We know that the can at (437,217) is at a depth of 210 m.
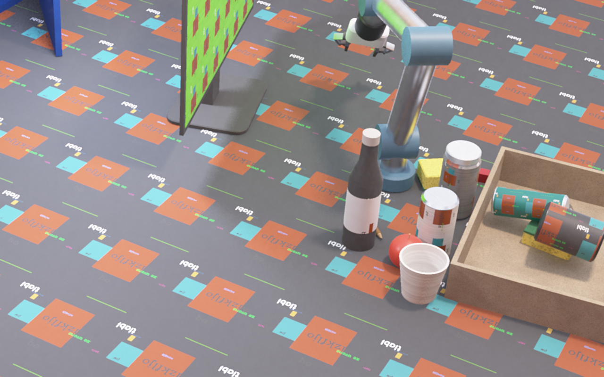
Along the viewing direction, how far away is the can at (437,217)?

210 m can't be right. It looks like about 210cm.

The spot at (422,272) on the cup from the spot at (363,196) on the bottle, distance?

16cm

